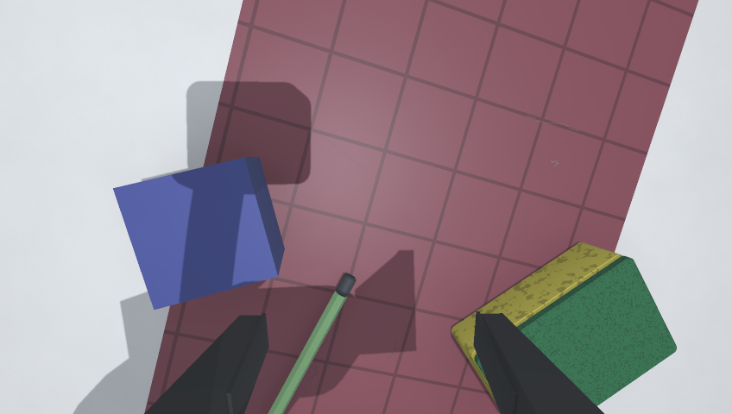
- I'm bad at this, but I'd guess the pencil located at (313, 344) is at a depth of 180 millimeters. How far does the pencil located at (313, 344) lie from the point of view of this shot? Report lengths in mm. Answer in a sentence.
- The camera sees the pencil located at (313, 344) at a depth of 219 millimeters.
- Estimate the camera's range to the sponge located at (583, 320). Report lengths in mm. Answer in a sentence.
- The depth at the sponge located at (583, 320) is 203 millimeters.
